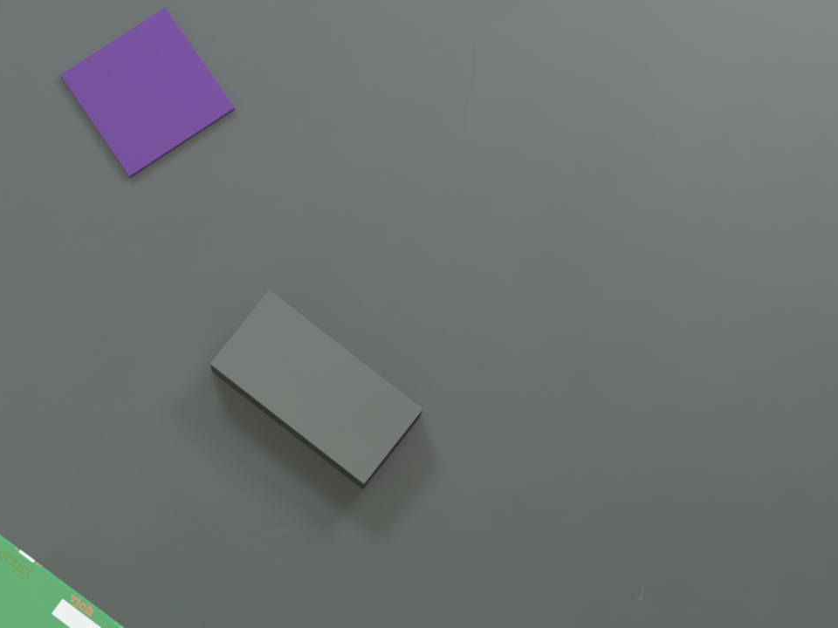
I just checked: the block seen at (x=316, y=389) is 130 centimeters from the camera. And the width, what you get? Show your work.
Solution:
Depth = 130.0 cm (given)
Endpoints: (284, 428), (346, 349)
Apparent span = sqrt((346 - 284)**2 + (428 - 349)**2) = 100 px
Focal length ~ 2630 px
Actual span = depth * apparent span / focal length = 130.0 * 100 / 2630 = 4.9 cm
